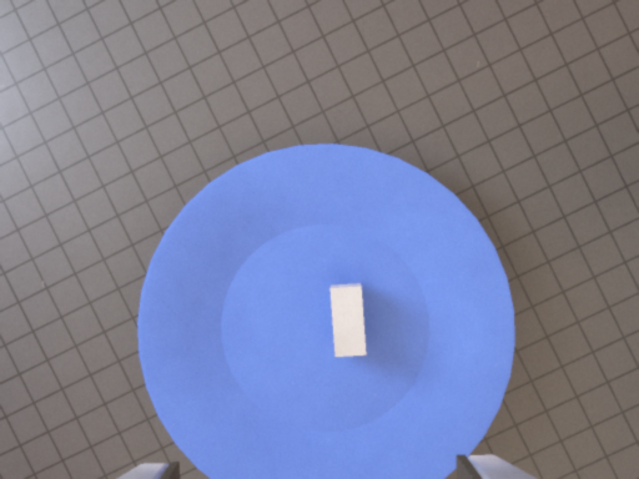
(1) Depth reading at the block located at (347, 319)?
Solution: Its depth is about 0.399m.
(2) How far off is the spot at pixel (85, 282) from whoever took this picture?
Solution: It's 0.431m away.
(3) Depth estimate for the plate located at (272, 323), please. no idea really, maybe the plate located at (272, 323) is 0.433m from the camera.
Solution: 0.422m, roughly.
